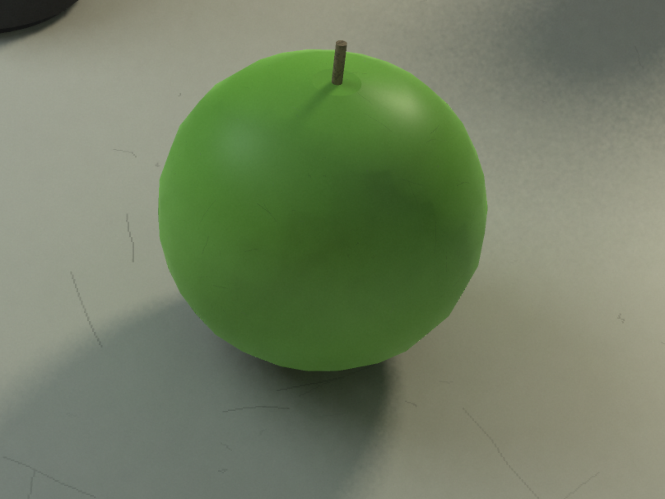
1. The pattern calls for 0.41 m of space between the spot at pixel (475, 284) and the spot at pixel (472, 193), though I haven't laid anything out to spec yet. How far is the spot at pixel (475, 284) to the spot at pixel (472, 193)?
0.064 m
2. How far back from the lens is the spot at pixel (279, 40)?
0.522 m
